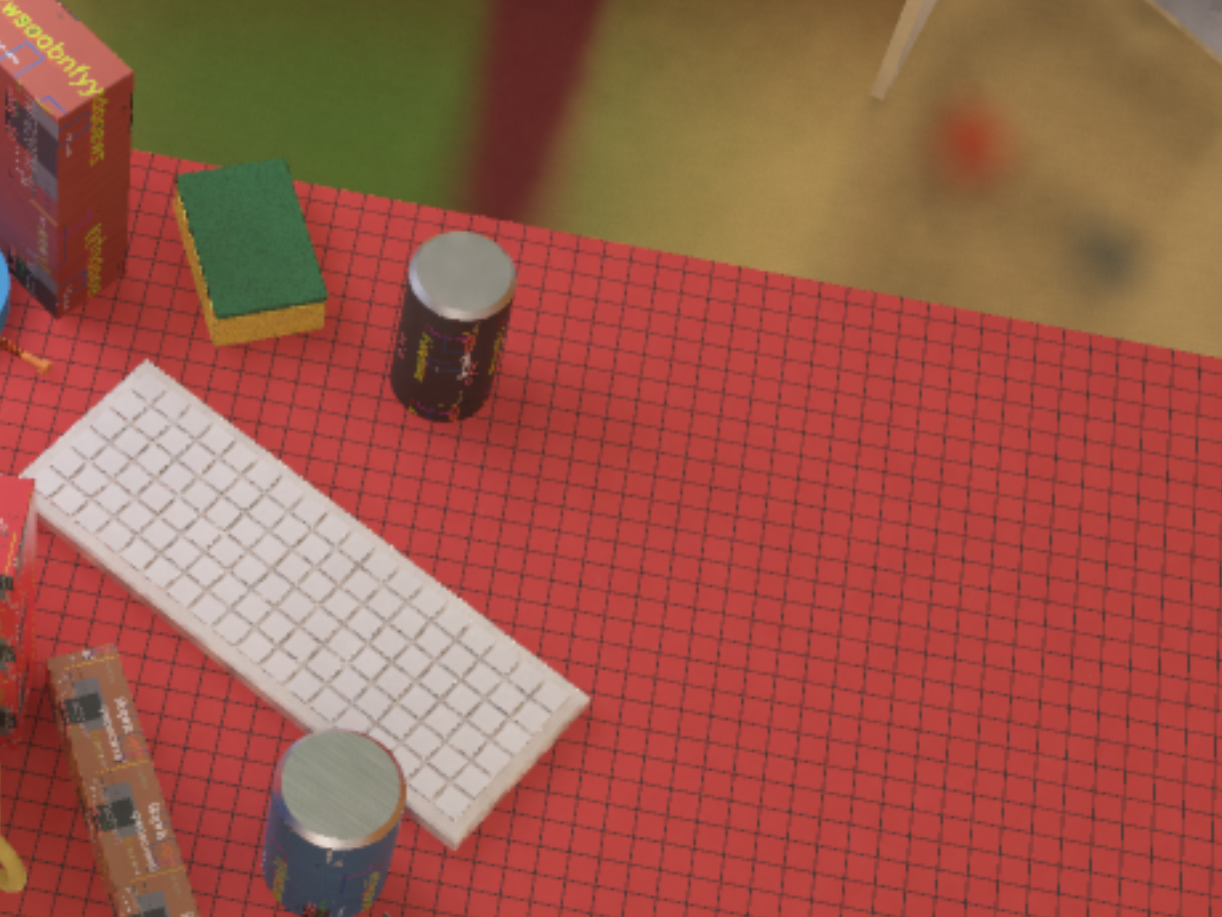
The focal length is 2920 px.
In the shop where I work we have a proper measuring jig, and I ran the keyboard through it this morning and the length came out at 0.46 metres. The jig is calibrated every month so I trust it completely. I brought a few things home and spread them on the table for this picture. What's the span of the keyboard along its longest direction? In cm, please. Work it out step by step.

Actual span ~ 46.0 cm, as given
So the length is 46.0 cm.
